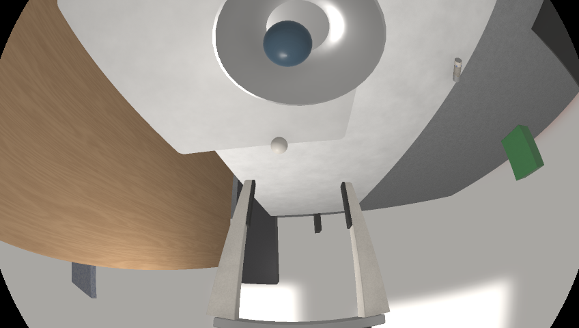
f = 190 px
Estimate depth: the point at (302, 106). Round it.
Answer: 0.34 m
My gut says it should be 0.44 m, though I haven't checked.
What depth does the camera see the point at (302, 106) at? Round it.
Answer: 0.34 m
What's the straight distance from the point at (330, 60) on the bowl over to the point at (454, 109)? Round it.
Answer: 1.62 m
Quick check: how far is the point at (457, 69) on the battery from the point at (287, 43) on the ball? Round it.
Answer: 0.3 m
